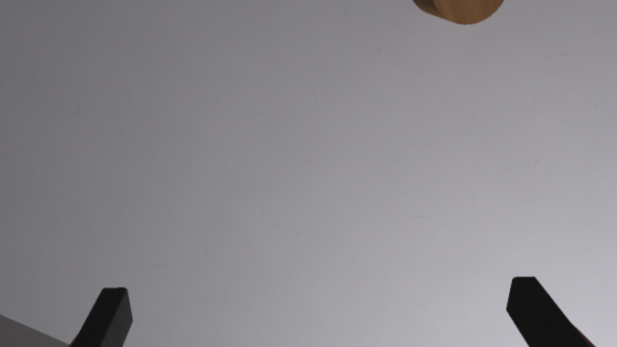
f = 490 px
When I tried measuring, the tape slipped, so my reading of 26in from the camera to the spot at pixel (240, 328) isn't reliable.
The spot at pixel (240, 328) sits 18.8in from the camera.
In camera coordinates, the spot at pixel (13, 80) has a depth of 14.8in.
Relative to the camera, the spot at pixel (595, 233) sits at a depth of 17.9in.
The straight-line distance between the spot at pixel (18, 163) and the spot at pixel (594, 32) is 18.5in.
